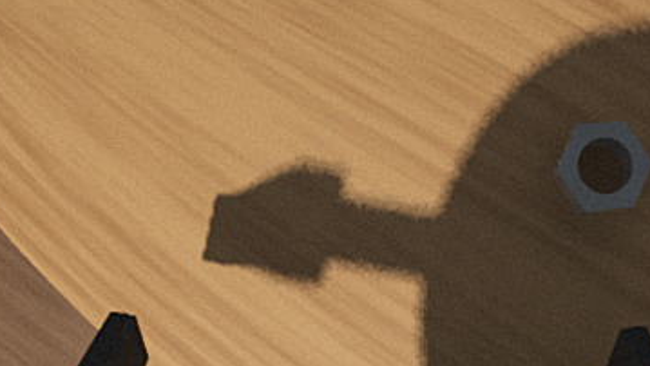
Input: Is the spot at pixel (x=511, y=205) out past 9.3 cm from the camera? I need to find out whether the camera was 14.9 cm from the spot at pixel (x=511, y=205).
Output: yes
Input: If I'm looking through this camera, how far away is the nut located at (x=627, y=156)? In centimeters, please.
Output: 12.2 cm
